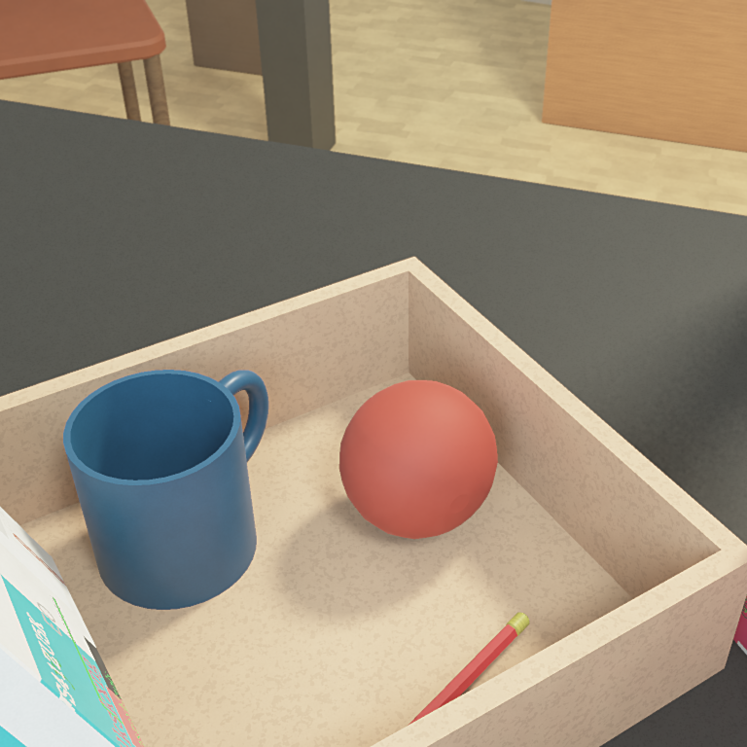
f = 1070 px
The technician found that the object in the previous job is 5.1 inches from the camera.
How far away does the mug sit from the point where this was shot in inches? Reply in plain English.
In camera coordinates, the mug has a depth of 18.1 inches.

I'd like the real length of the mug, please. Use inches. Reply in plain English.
The span of the mug along its longest direction is 4.4 inches.

